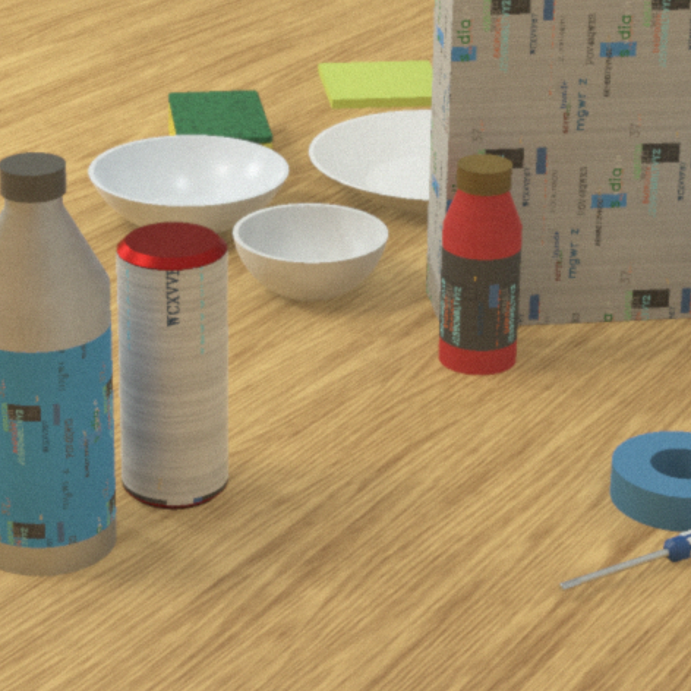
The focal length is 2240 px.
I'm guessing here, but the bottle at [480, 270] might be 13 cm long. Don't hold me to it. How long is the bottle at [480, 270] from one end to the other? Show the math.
Depth ~ 123.3 cm
Opposite edges: (476, 375), (485, 154)
Size in the image = sqrt((485 - 476)**2 + (375 - 154)**2) = 221 px
Real size = depth * size in the image / focal length = 123.3 * 221 / 2240 = 12.2 cm
